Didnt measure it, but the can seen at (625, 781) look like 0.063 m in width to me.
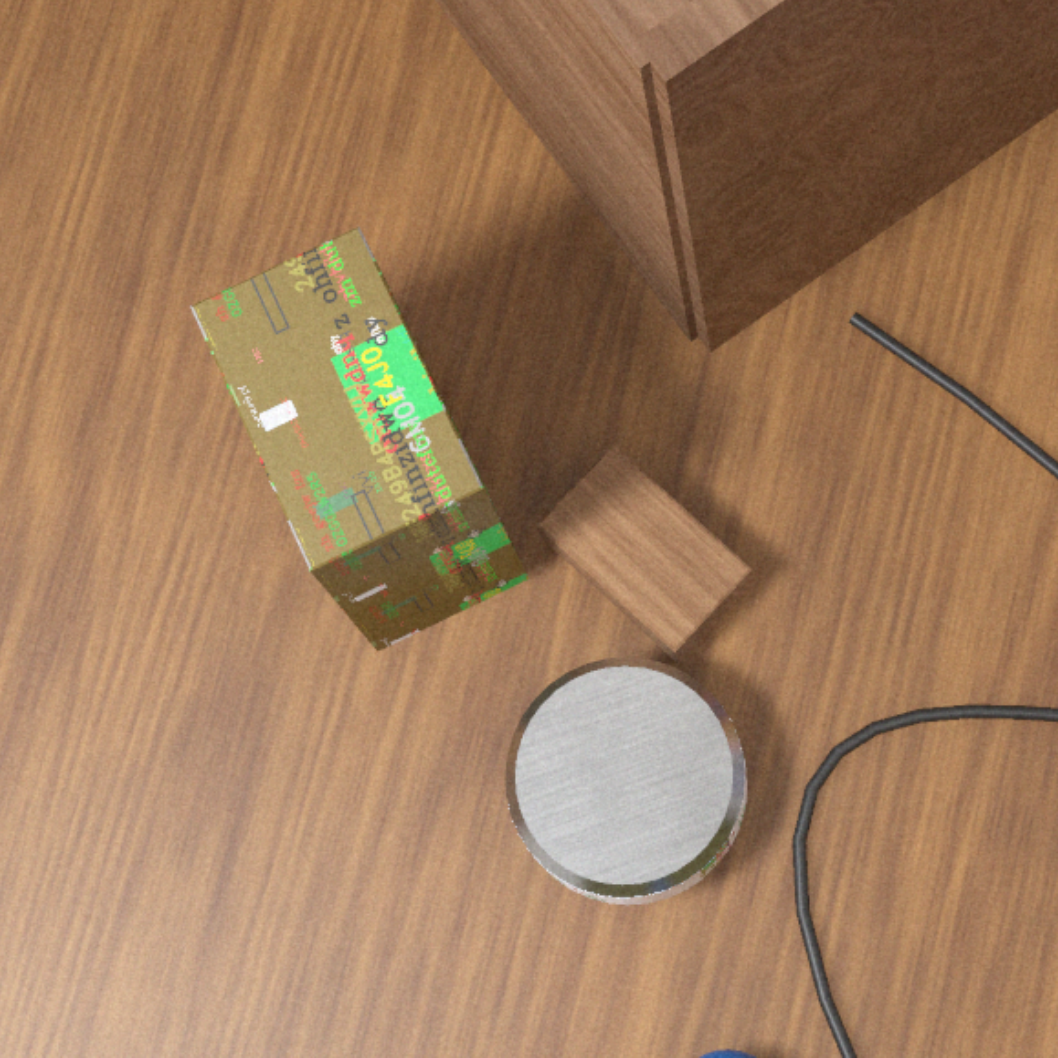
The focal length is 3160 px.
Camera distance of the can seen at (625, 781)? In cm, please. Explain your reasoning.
Real span ~ 8.6 cm
Endpoints: (540, 694), (714, 867)
Span in the image = sqrt((714 - 540)**2 + (867 - 694)**2) = 245 px
Distance from the camera = focal length * real span / span in the image = 3160 * 8.6 / 245 = 110.9 cm
